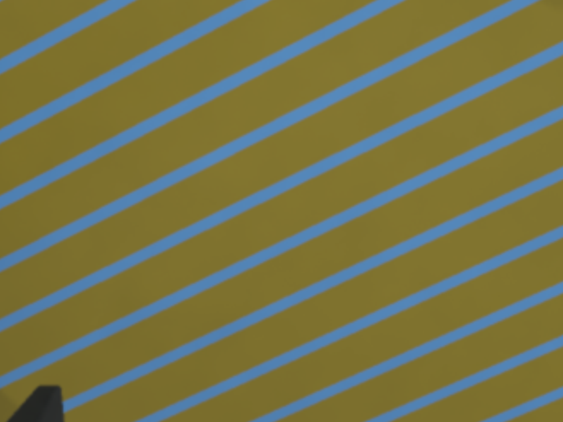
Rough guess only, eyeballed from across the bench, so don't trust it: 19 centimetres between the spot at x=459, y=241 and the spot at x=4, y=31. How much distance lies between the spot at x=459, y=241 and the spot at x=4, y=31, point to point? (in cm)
19.2

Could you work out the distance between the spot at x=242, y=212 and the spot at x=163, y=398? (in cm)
9.5

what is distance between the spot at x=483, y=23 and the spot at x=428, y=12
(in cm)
2.1

